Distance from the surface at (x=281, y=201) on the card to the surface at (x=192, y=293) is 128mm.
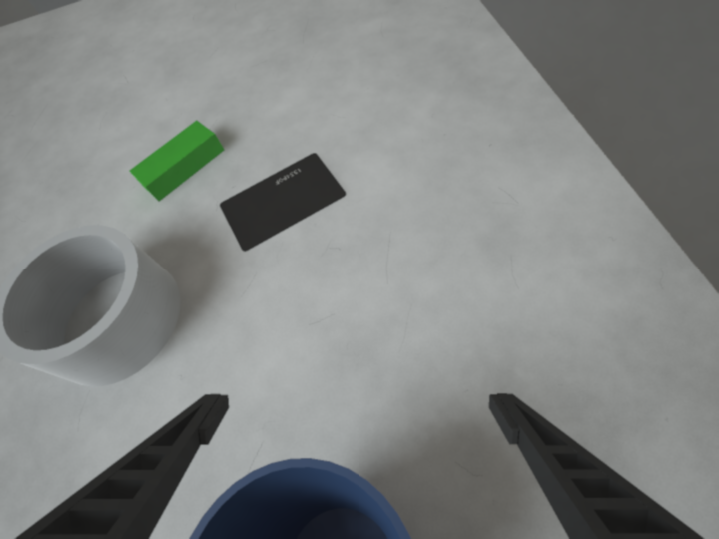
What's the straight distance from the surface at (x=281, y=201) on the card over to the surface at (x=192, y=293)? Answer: 128mm
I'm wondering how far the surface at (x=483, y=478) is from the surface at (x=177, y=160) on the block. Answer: Around 421mm
